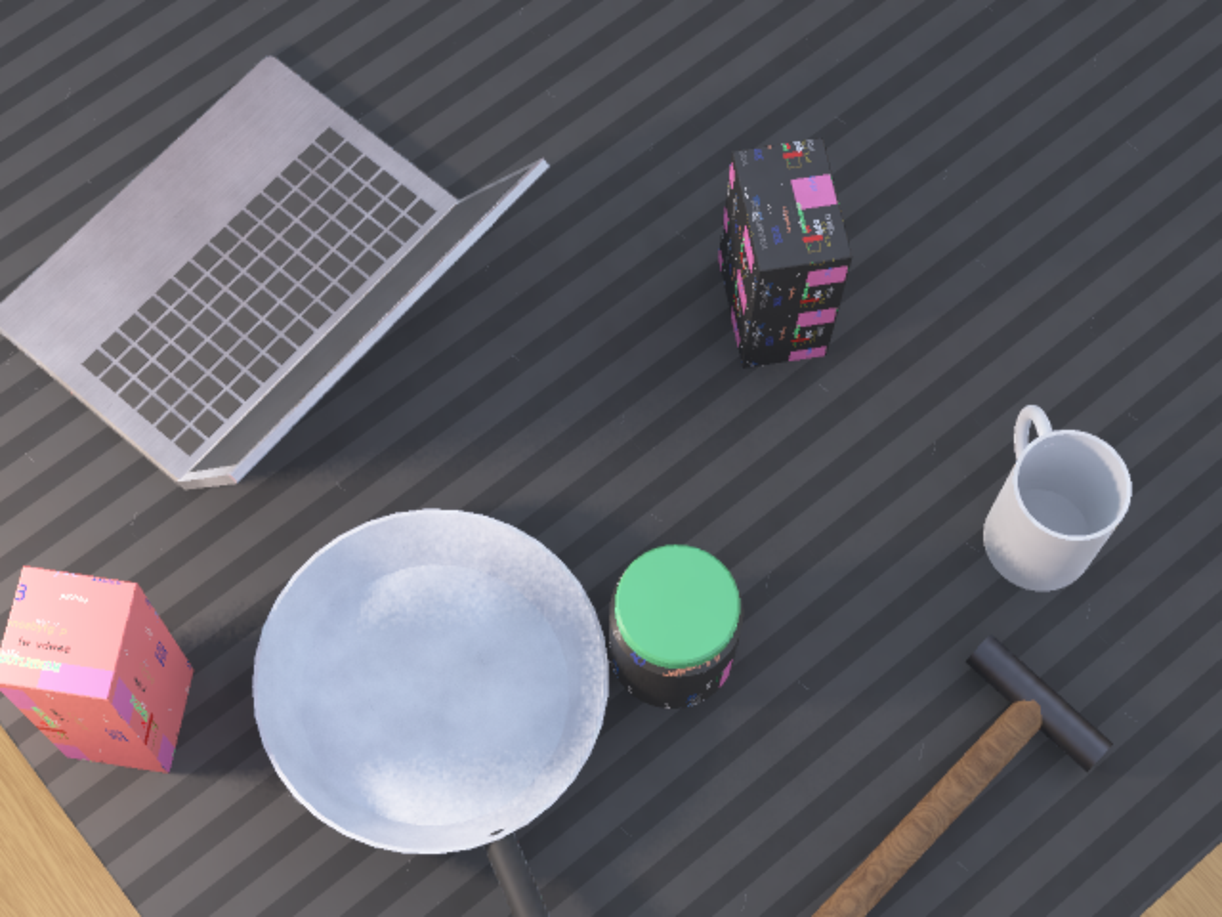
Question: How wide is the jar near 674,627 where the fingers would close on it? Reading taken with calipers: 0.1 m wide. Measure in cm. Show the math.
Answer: Real span ≈ 10.0 cm (from the question)
There's nothing to calculate: the width is 10.0 cm.
